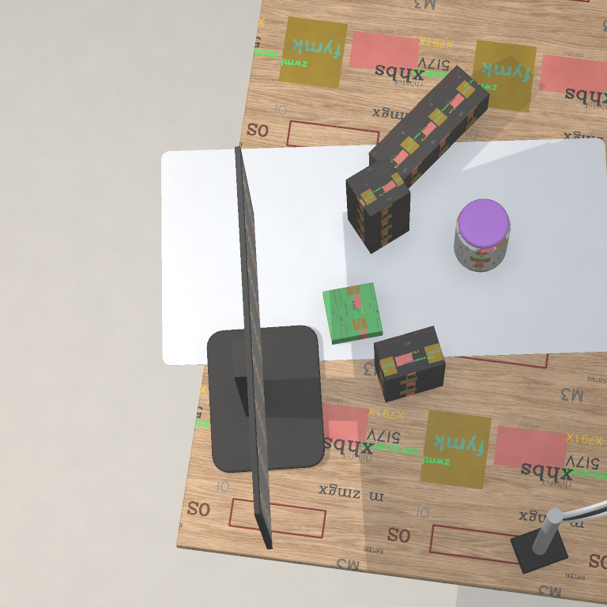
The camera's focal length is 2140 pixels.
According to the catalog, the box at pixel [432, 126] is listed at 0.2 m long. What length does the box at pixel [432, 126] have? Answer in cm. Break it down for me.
Physical span = 20.0 cm (from the question)
So the length is 20.0 cm.
